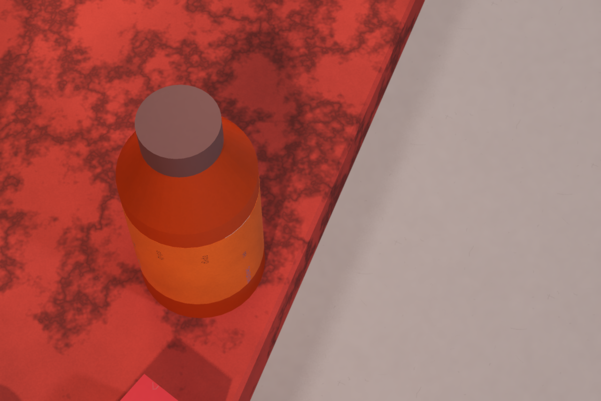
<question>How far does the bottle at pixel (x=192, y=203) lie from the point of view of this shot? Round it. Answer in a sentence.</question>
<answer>I'd say 44 cm.</answer>
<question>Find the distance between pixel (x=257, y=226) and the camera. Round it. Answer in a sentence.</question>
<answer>It's about 48 cm away.</answer>
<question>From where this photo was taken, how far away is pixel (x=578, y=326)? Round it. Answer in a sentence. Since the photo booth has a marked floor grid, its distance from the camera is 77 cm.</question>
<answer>The stated value is 77 cm.</answer>
